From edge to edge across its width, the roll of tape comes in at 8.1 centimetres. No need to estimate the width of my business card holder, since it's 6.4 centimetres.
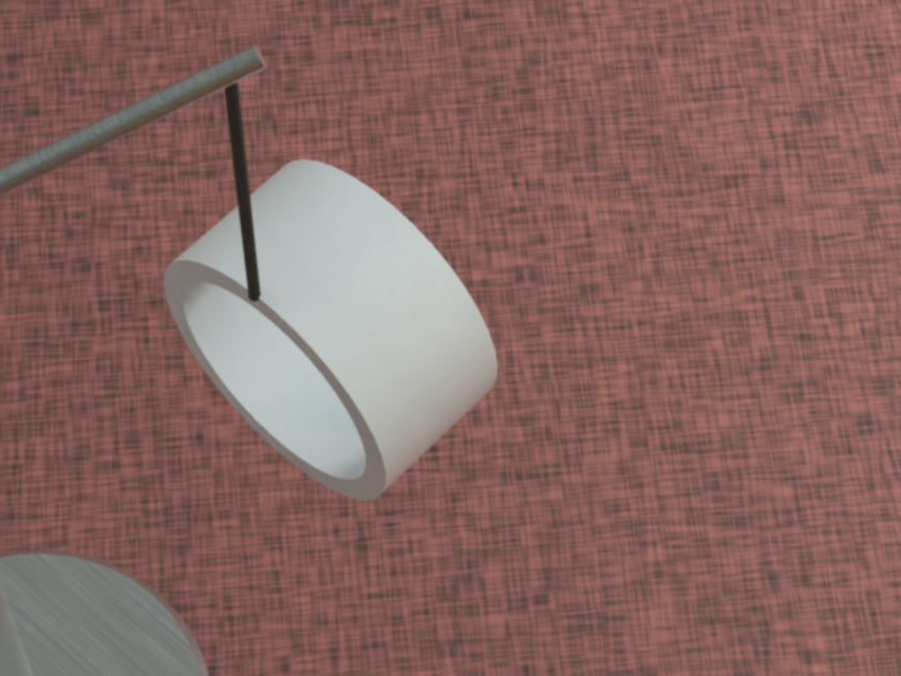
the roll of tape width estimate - 8.1 centimetres
